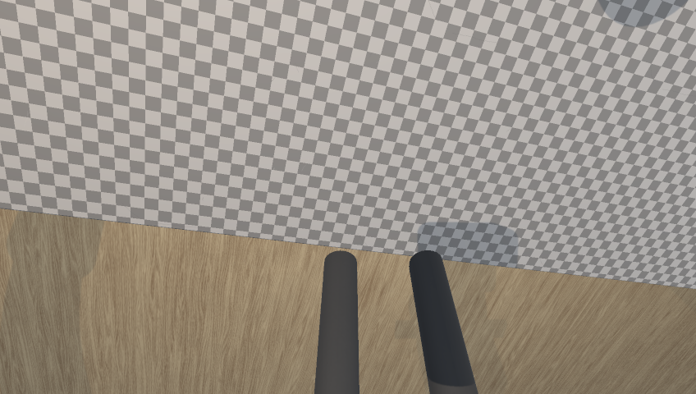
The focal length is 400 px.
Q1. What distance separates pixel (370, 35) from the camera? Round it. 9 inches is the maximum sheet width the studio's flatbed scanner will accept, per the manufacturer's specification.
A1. 10 inches.

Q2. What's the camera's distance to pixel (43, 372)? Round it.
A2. 50 inches.

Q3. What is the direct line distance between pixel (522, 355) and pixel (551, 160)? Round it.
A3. 60 inches.

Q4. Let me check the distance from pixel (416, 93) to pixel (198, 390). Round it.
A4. 59 inches.

